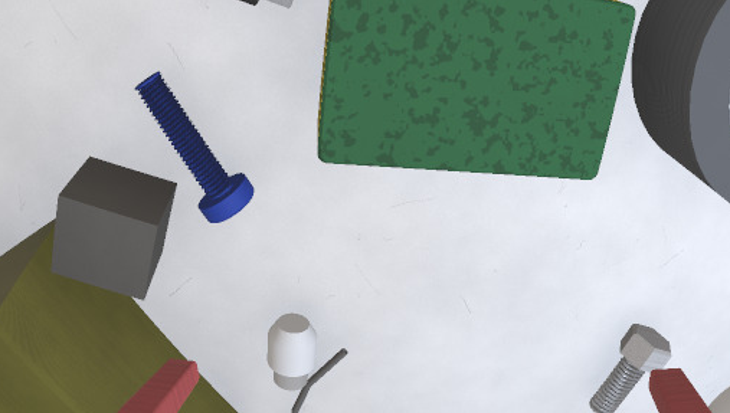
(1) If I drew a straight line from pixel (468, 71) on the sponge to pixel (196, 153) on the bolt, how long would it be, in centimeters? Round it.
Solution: 10 cm.
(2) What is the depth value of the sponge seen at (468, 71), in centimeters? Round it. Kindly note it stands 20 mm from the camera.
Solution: It looks closer to 20 cm, so I'd double-check that 20 mm.
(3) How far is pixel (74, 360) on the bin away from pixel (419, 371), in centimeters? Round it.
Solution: 17 cm.
